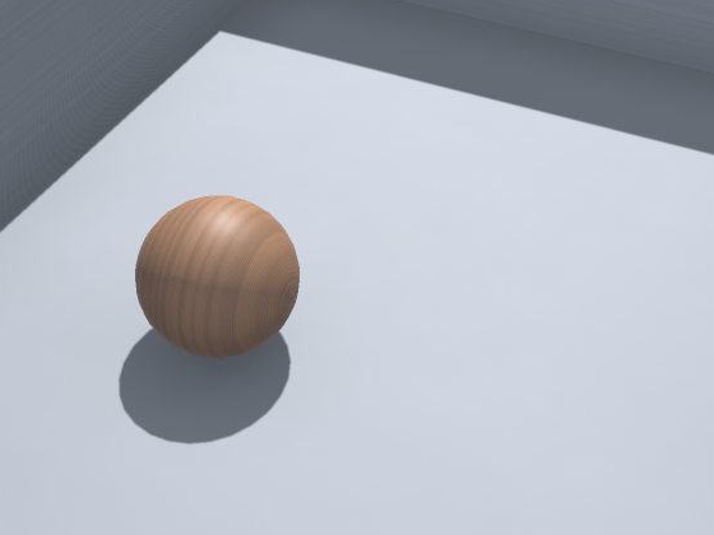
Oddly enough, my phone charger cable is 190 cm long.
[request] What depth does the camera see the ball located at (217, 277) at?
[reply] 44.3 cm
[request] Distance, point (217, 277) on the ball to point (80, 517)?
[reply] 8.6 cm
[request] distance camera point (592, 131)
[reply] 59.3 cm
